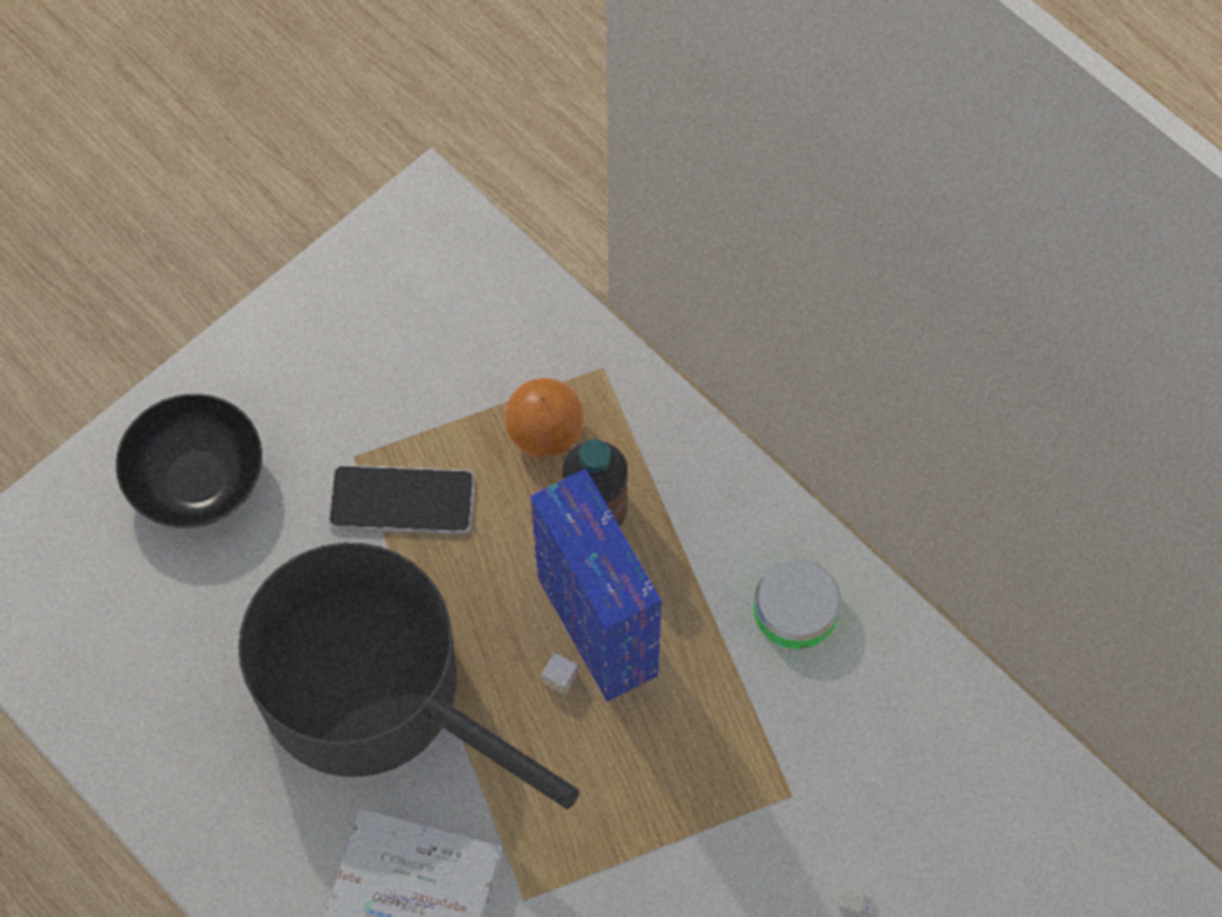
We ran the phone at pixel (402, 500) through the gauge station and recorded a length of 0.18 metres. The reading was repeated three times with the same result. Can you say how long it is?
0.18 metres
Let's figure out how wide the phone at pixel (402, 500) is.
0.09 metres
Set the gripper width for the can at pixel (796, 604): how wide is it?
0.11 metres
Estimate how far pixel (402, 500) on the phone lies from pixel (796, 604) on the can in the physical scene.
0.52 metres
